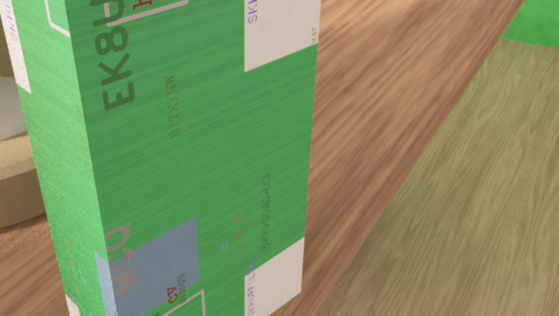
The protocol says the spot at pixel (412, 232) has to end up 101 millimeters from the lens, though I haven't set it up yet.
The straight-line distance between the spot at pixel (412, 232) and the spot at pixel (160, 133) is 1602 millimeters.
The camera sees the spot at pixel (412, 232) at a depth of 1714 millimeters.
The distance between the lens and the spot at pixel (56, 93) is 163 millimeters.
